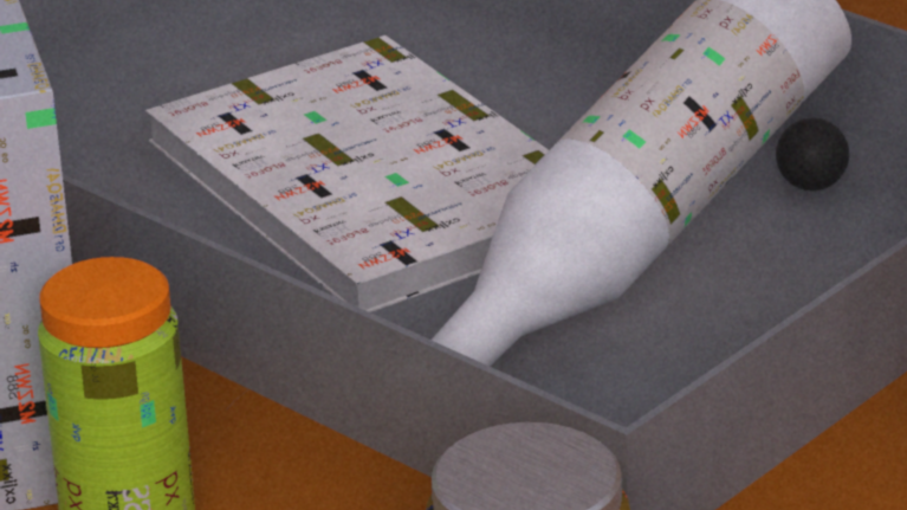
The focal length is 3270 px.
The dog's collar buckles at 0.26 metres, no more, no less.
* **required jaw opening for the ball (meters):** 0.04
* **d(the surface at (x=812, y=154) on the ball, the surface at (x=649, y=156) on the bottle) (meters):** 0.17
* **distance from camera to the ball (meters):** 1.75
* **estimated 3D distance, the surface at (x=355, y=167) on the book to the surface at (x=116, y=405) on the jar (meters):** 0.36
